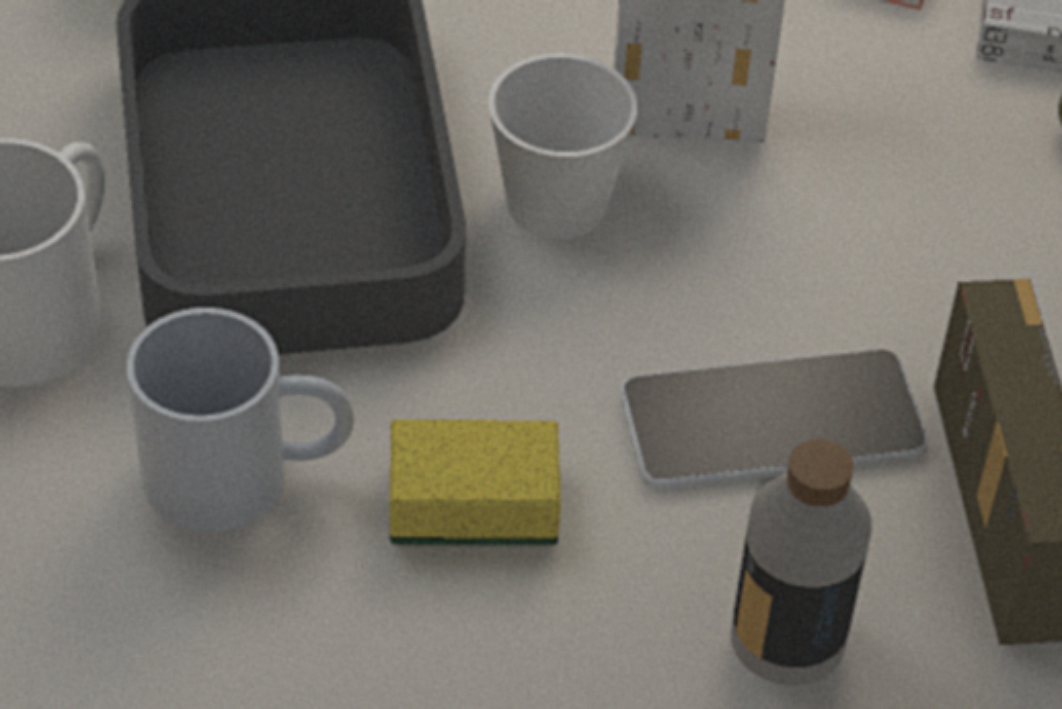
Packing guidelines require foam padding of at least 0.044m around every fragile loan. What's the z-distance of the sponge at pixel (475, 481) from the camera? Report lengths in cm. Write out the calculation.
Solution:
Actual span ≈ 8.4 cm
Edges: (391, 482), (559, 482)
Span in the image = 559 − 391 = 168 px
Focal length ≈ 2610 px
Distance = focal length × actual span / span in the image = 2610 × 8.4 / 168 = 130.5 cm
